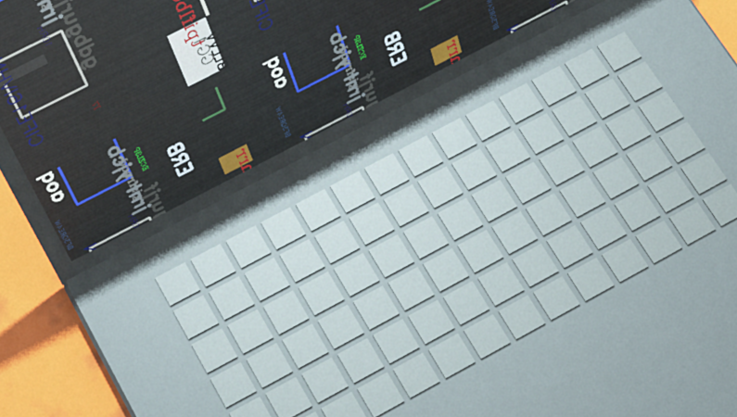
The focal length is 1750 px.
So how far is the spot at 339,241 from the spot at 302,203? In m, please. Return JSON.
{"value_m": 0.027}
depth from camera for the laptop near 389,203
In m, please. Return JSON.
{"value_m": 0.841}
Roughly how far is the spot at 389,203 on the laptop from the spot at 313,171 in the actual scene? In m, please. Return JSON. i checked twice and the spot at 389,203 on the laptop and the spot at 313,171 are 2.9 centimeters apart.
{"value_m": 0.029}
